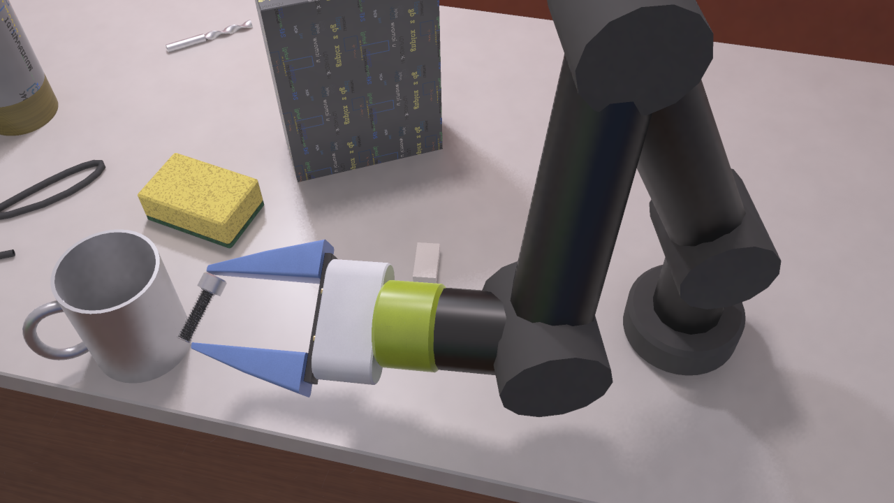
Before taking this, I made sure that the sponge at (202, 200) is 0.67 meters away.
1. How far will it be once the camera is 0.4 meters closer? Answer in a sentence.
That comes to 0.27 meters.
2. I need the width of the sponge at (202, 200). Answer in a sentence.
The width across the sponge at (202, 200) works out to 0.06 meters.
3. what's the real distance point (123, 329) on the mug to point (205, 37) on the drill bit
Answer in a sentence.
A straight line from point (123, 329) on the mug to point (205, 37) on the drill bit would be 0.39 meters long.
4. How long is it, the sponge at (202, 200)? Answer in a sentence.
The longest visible dimension of the sponge at (202, 200) is 0.09 meters.
